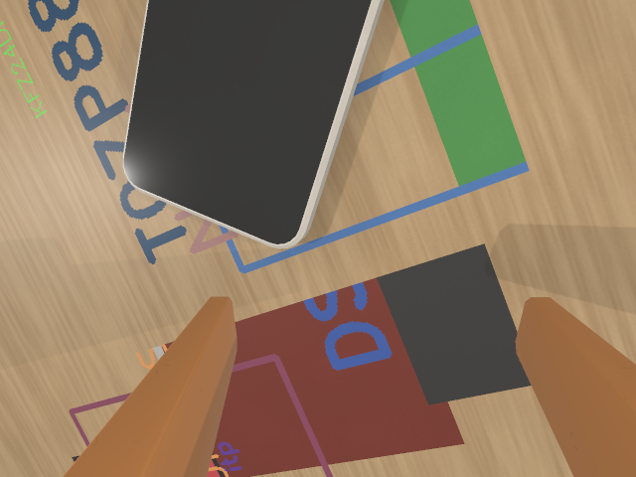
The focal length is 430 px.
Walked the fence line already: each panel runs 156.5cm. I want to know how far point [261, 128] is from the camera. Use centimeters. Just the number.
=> 13.6
